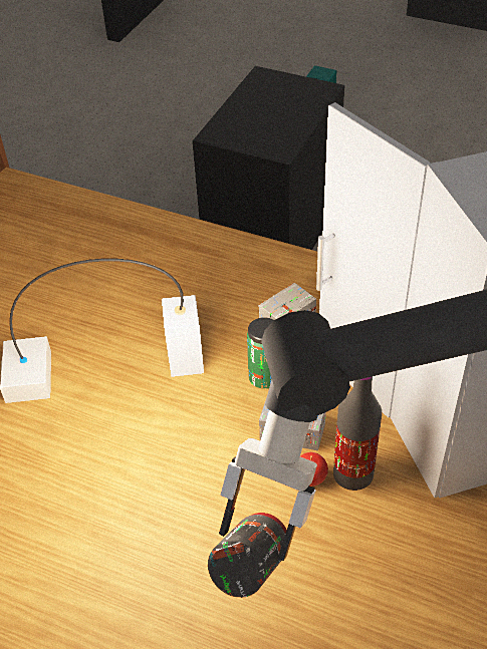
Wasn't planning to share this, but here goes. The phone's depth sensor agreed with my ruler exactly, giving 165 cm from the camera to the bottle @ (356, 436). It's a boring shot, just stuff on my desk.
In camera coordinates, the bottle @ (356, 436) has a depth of 165 cm.
